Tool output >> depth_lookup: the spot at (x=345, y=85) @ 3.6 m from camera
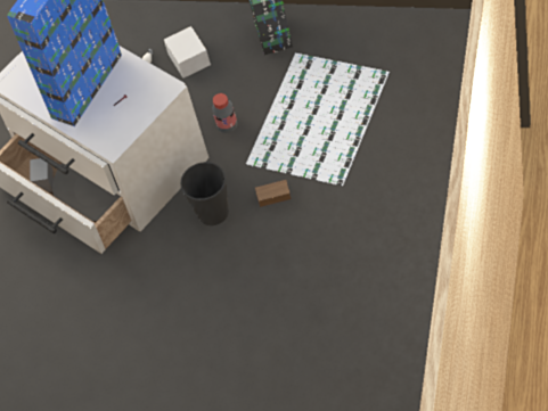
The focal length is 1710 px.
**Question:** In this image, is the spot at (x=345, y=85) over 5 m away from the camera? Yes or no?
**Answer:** no

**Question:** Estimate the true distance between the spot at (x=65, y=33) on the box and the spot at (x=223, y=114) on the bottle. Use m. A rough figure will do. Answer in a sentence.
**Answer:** Measured in 3D, the distance from the spot at (x=65, y=33) on the box to the spot at (x=223, y=114) on the bottle is 0.5 m.

